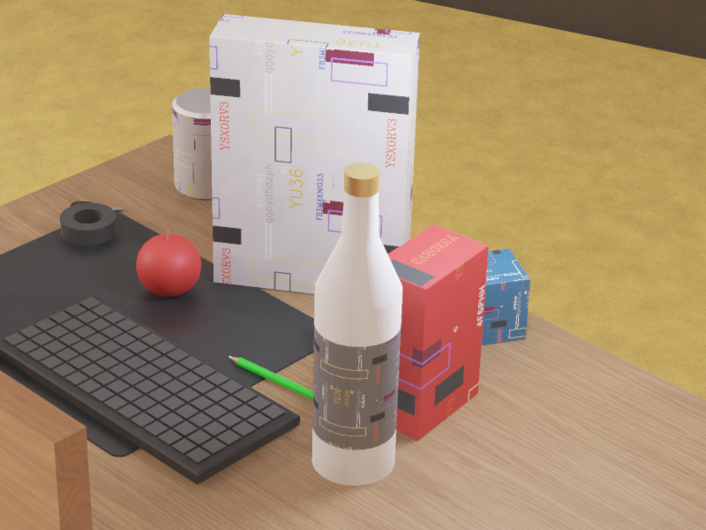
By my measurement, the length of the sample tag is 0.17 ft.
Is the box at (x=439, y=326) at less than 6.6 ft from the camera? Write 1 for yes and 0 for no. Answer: 1
